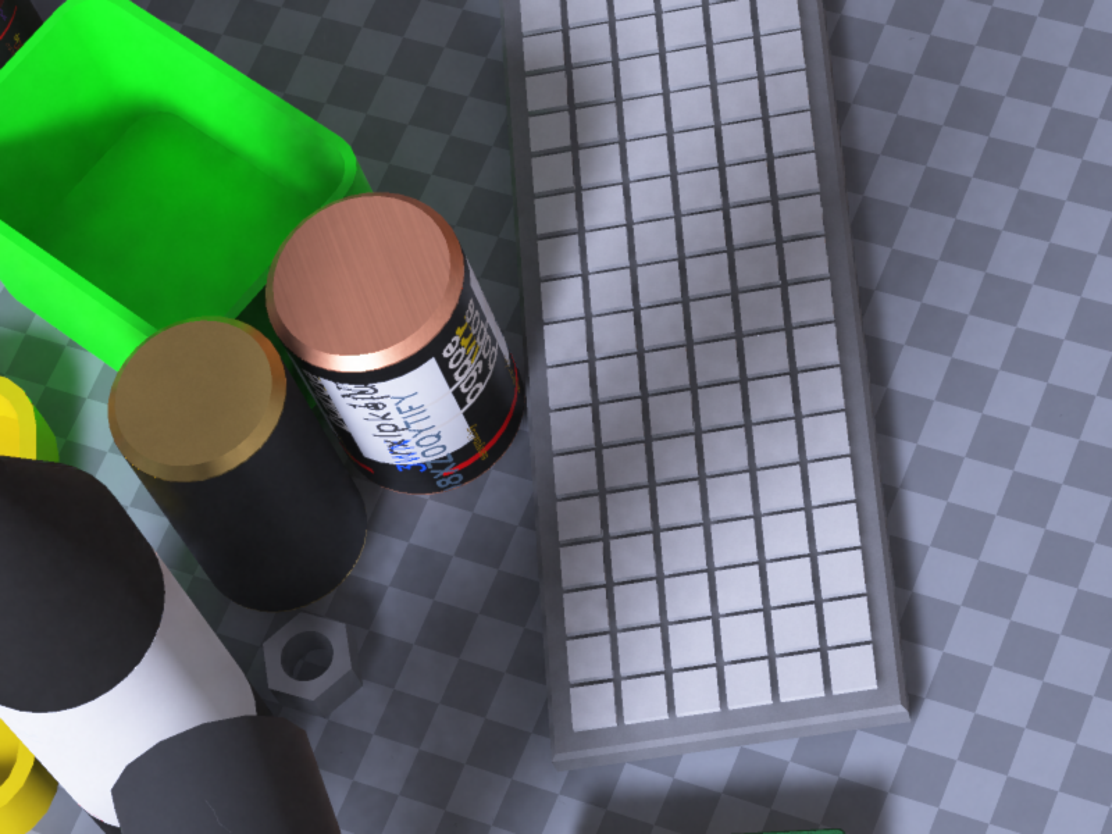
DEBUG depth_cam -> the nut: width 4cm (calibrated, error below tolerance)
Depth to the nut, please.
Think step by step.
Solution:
Actual size ≈ 4.0 cm (as stated)
Endpoints: (275, 696), (350, 632)
Apparent size = √((350 - 275)² + (696 - 632)²) = 99 px
Focal length ≈ 3620 px
Distance = focal length · actual size / apparent size = 3620 · 4.0 / 99 = 146.3 cm
